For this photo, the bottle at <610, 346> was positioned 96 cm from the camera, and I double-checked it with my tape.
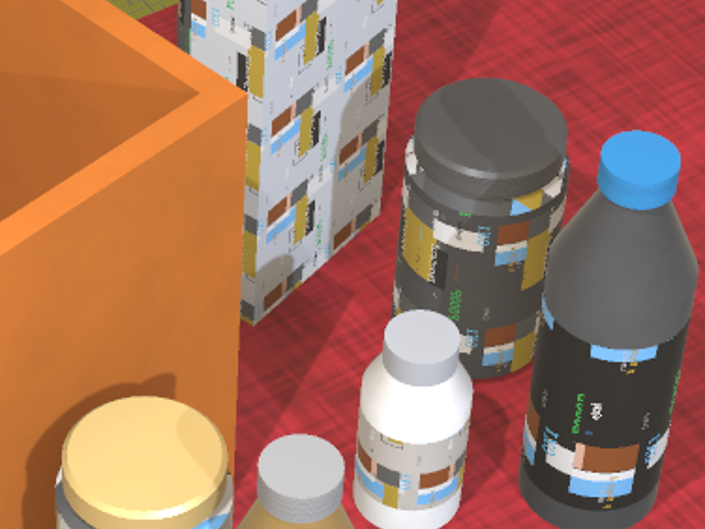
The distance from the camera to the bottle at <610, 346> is 96 cm.
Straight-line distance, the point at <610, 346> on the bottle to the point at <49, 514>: 19.2 cm.
